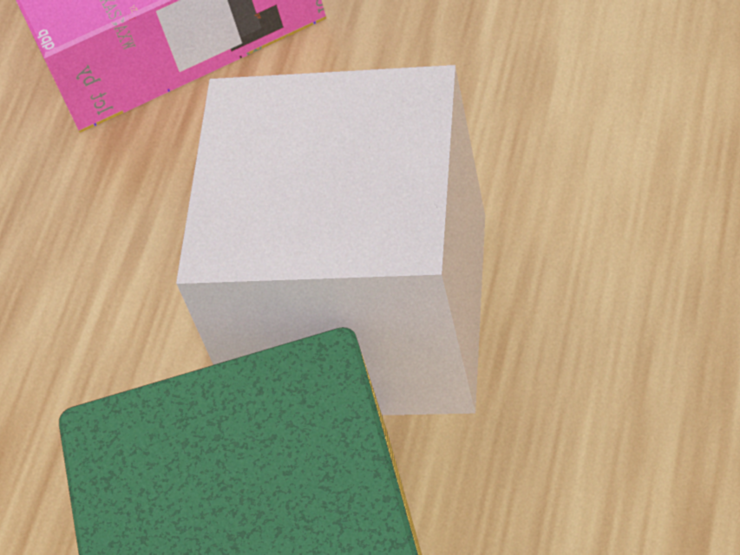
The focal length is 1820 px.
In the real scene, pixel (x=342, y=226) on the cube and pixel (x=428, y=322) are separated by 2.6cm, point to point.
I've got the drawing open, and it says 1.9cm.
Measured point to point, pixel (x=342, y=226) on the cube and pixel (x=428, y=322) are 1.9cm apart.
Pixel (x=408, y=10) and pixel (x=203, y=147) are 7.7cm apart.
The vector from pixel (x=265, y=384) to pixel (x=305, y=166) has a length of 3.4cm.
